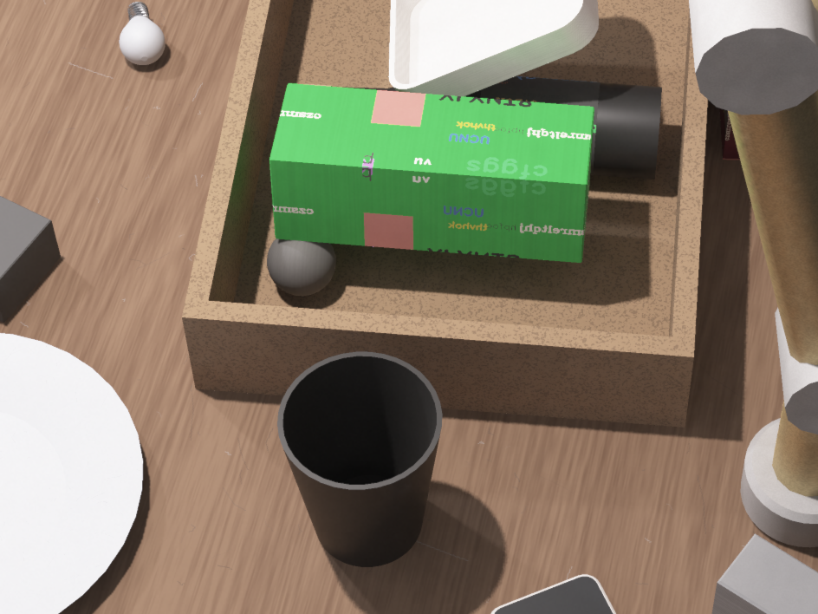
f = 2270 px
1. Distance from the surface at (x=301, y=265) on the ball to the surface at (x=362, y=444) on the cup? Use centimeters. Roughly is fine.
13 centimeters
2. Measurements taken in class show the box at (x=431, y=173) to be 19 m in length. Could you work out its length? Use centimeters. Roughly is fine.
That 19 m doesn't fit this picture. I'd estimate 19 centimeters.
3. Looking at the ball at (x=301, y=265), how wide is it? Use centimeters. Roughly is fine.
4 centimeters
